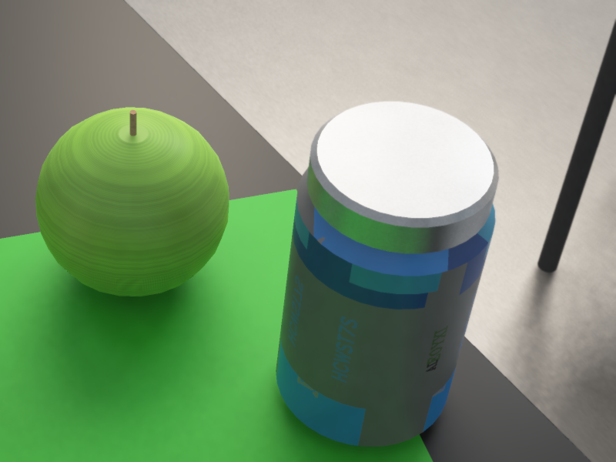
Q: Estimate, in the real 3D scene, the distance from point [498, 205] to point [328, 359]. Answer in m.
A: 1.412 meters
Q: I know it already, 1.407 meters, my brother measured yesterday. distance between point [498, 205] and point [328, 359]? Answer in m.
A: 1.407 meters
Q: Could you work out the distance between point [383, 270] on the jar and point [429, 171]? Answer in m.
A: 0.034 meters
